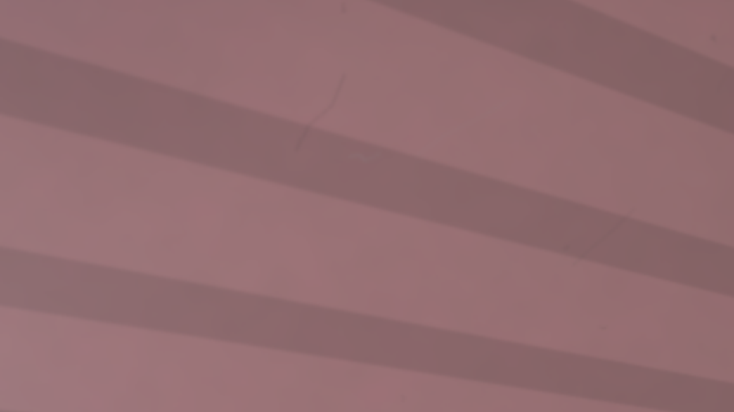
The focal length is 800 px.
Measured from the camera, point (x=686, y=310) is 21 cm away.
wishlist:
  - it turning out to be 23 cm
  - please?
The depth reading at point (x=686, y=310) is 21 cm.
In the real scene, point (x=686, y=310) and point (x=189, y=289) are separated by 13 cm, point to point.
